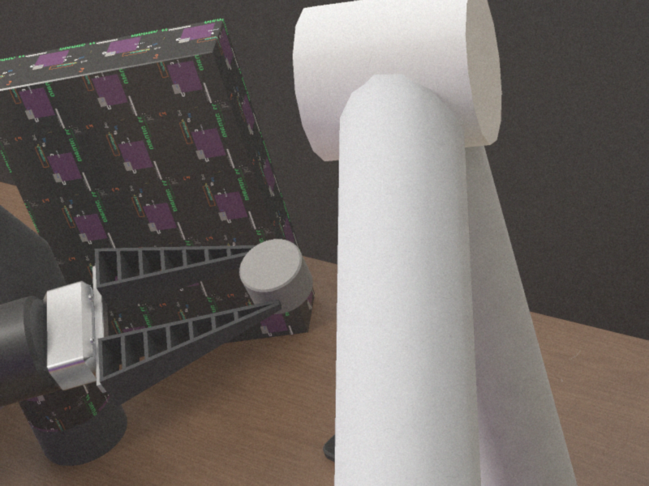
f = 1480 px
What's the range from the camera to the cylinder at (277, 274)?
Around 898 mm
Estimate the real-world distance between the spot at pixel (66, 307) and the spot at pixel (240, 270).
Around 115 mm
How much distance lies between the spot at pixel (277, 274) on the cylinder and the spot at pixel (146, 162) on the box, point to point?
Around 335 mm
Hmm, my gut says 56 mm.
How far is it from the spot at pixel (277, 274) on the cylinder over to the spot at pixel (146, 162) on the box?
Around 335 mm
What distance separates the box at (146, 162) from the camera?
Around 1201 mm
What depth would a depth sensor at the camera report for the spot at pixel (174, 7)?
Around 1764 mm
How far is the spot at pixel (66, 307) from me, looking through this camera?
Around 931 mm
